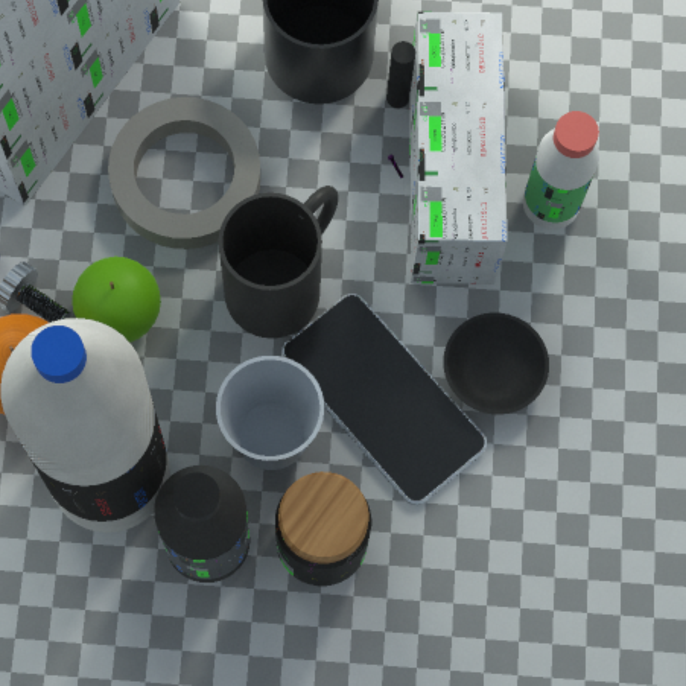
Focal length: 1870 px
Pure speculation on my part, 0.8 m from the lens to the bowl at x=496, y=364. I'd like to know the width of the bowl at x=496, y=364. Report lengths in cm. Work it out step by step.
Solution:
Depth ≈ 136.0 cm
Edges: (443, 363), (548, 363)
Size in pixels = 548 − 443 = 105 px
Real size = depth × size in pixels / focal length = 136.0 × 105 / 1870 = 7.6 cm
